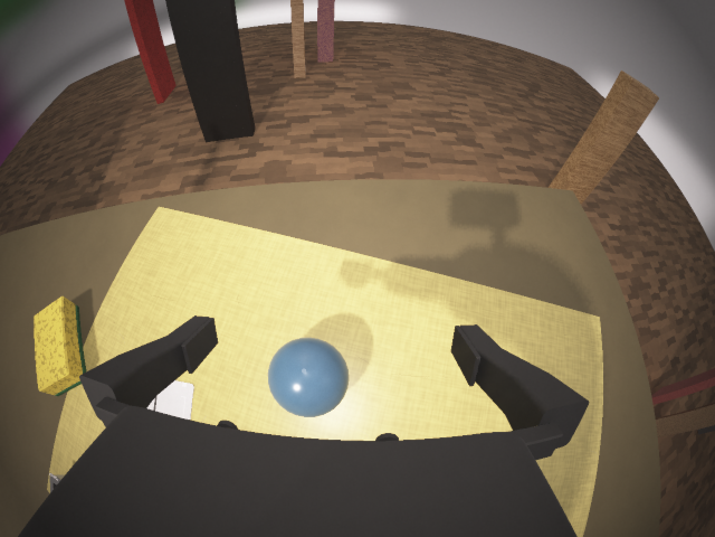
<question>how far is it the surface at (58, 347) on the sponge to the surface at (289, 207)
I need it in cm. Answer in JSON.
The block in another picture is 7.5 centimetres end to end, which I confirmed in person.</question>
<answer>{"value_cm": 28.9}</answer>
